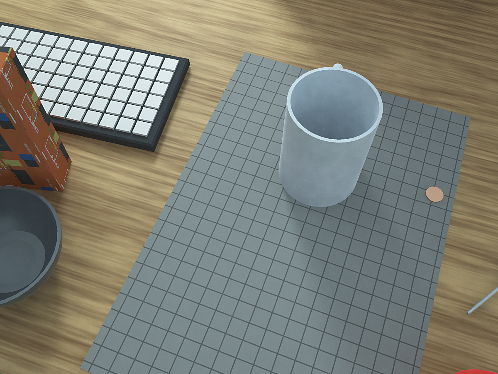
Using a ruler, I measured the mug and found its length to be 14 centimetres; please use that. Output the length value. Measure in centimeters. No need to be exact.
14 centimetres

